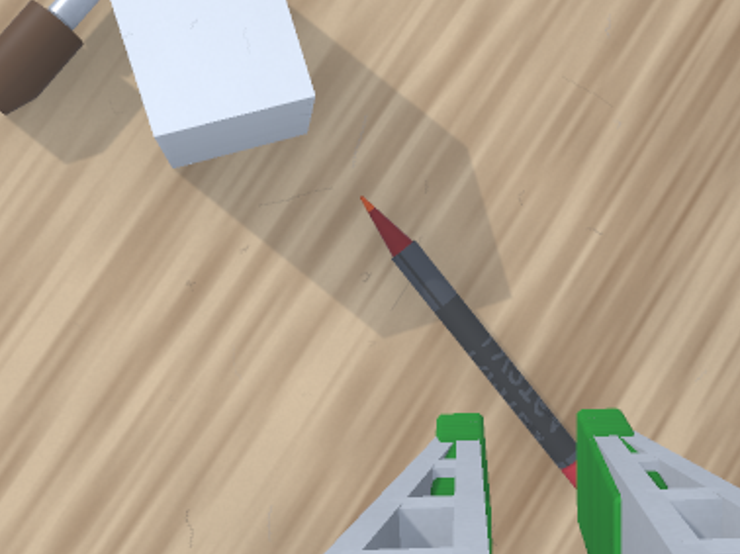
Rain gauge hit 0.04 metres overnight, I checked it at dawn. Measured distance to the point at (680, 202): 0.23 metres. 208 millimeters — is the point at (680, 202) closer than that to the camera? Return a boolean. false
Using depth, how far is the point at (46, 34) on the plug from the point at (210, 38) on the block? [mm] 42 millimeters
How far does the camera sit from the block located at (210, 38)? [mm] 183 millimeters
